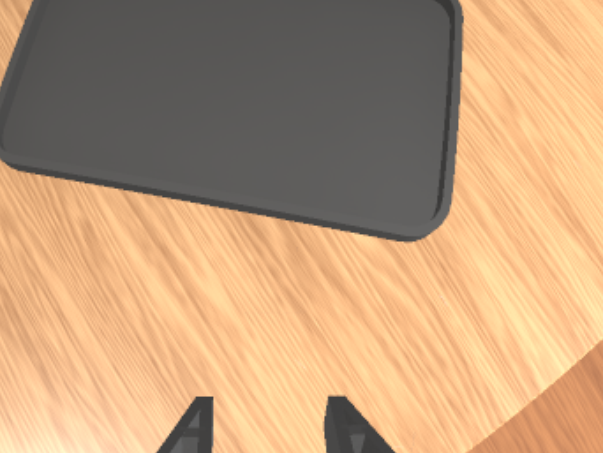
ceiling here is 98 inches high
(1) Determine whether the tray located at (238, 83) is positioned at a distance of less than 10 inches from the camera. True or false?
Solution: False.
